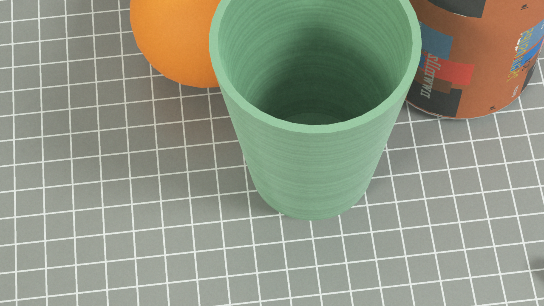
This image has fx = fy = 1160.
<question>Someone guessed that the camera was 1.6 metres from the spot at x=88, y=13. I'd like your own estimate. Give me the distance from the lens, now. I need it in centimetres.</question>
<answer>roughly 50.6 cm</answer>
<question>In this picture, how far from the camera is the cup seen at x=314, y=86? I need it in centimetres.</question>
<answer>roughly 46.3 cm</answer>
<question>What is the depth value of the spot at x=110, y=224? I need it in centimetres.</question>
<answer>roughly 46.1 cm</answer>
